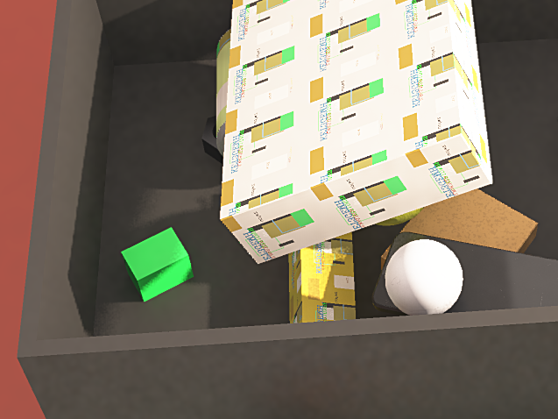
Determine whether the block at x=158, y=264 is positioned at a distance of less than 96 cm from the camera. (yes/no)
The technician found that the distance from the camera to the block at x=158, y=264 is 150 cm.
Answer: no
